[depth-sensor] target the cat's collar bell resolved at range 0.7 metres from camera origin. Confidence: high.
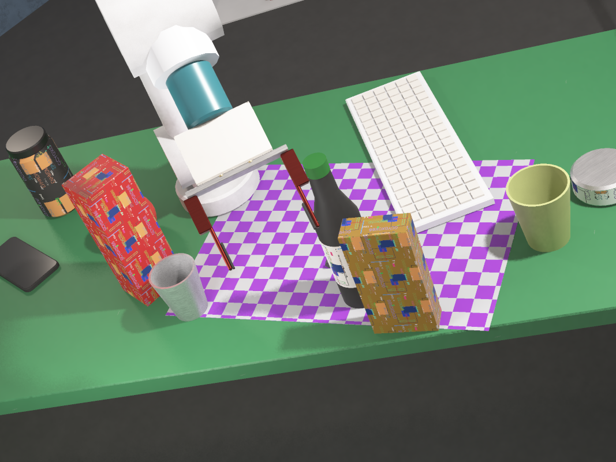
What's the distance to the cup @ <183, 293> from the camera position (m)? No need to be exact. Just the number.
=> 1.5
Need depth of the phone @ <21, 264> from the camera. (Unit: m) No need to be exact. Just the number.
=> 1.7
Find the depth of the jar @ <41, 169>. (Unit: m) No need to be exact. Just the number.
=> 1.7
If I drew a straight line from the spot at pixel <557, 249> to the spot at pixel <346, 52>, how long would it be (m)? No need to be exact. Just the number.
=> 1.7
